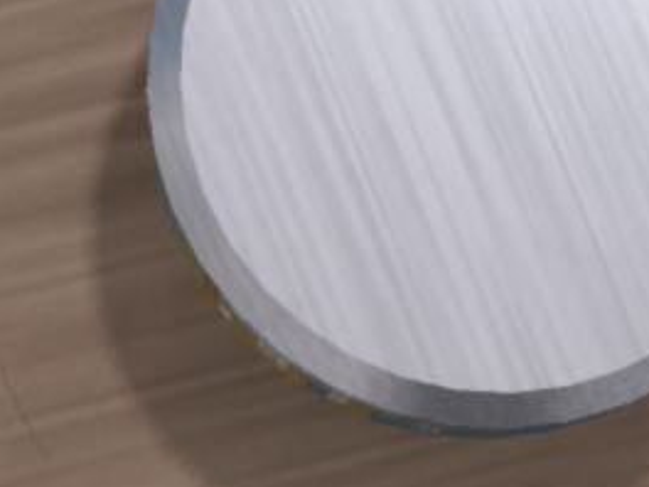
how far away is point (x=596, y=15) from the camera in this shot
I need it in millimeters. 448 mm
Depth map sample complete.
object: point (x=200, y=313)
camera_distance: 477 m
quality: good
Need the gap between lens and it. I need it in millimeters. I think there's been a mix-up: it looks like 477 mm, not 477 m.
